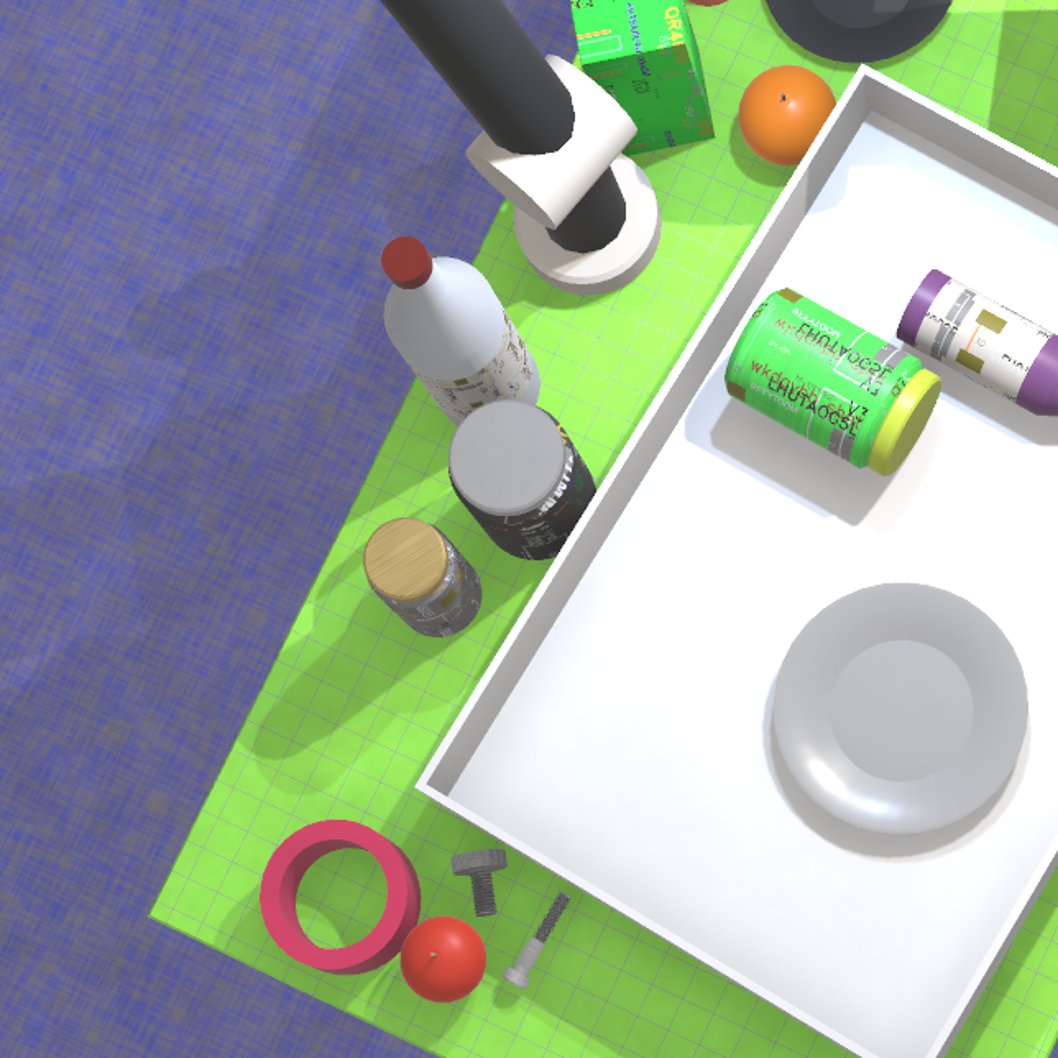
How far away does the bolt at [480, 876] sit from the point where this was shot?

7.3 ft

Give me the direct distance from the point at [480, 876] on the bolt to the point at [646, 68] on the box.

1.9 ft

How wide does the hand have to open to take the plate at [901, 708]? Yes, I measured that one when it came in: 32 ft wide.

Roughly 0.6 ft. The 32 ft figure must have the wrong number or unit.

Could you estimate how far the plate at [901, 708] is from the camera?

7.4 ft

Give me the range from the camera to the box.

7.2 ft

